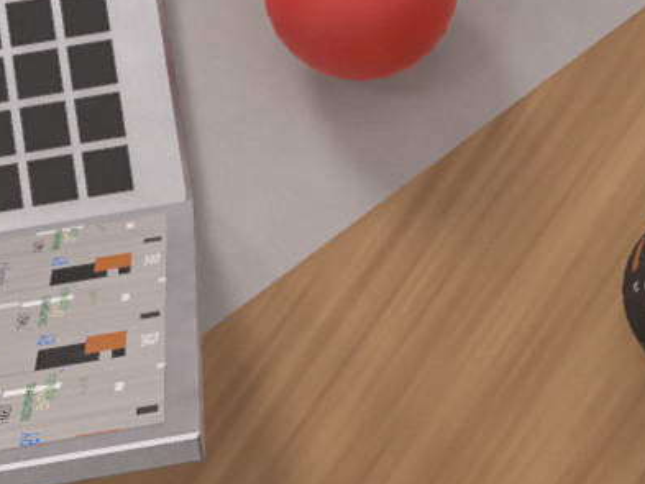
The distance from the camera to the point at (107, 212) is 25.5 in.
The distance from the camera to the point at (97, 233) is 24.7 in.
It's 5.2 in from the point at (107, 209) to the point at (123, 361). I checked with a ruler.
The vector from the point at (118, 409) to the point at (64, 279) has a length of 4.1 in.
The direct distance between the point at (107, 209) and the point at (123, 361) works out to 5.2 in.
